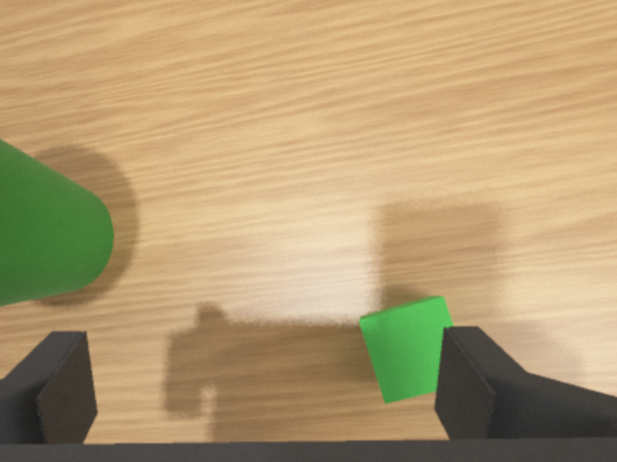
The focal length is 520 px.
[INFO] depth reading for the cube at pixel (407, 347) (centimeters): 16.2
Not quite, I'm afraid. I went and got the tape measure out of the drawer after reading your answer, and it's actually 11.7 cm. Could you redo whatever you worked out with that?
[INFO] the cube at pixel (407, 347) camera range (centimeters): 11.7
